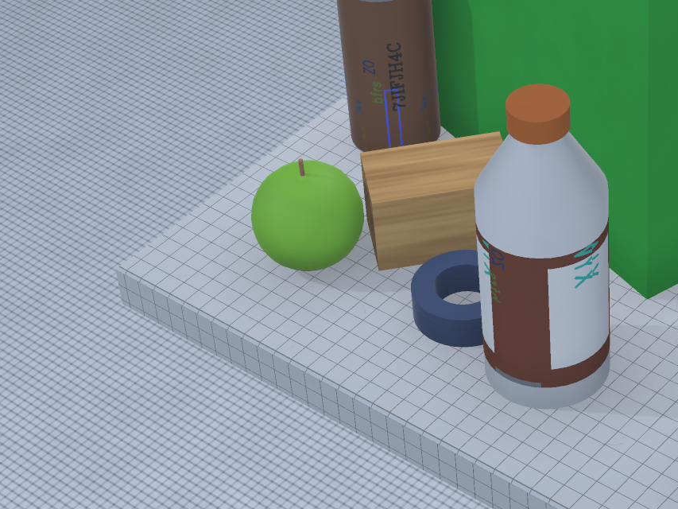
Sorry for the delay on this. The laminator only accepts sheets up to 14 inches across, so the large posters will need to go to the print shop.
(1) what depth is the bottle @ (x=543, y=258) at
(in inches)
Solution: 39.8 inches.
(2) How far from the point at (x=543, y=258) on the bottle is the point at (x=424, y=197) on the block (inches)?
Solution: 5.6 inches.
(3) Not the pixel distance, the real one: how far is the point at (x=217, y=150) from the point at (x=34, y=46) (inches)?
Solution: 13.1 inches.
